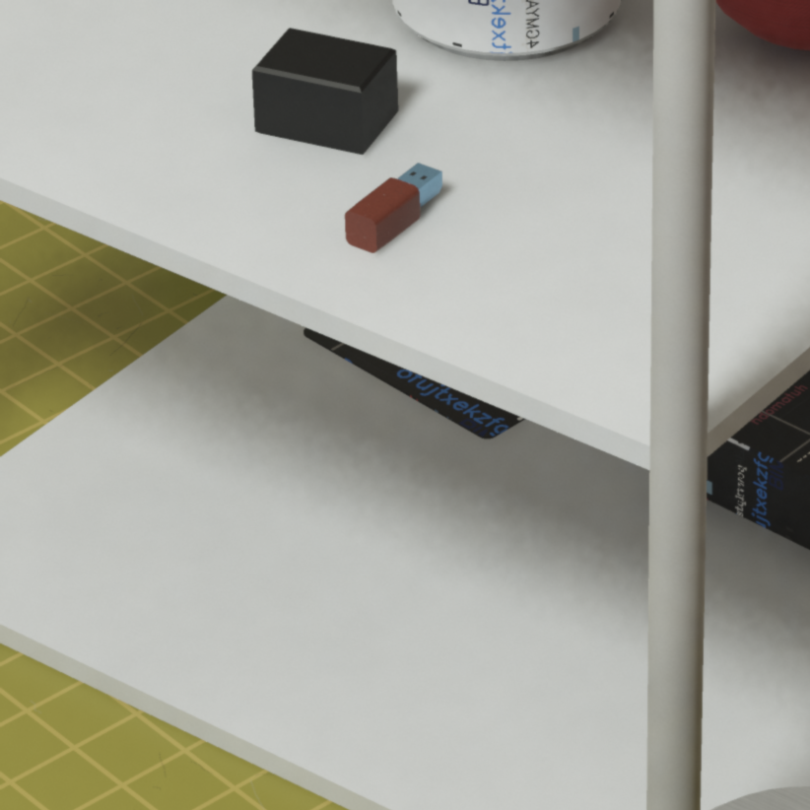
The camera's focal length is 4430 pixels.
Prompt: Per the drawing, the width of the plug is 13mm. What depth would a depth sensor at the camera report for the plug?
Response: 1165mm

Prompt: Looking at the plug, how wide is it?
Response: 13mm

